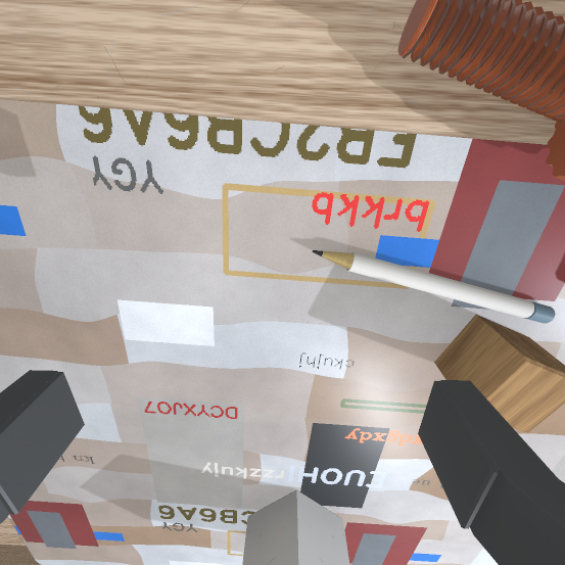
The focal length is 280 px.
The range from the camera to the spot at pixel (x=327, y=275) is 13.9 centimetres.
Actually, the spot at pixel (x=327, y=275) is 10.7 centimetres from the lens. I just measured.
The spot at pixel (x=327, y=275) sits 10.7 centimetres from the camera.
